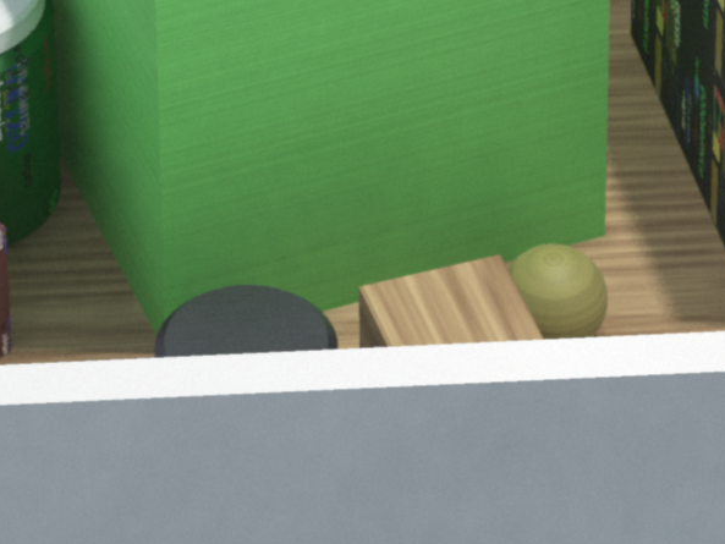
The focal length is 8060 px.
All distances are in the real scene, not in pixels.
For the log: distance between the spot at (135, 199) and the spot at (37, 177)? 0.06 m
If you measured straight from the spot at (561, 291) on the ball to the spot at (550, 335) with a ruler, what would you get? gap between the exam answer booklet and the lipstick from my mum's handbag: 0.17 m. 0.02 m
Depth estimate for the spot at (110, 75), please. 3.37 m
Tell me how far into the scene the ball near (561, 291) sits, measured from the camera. 3.37 m
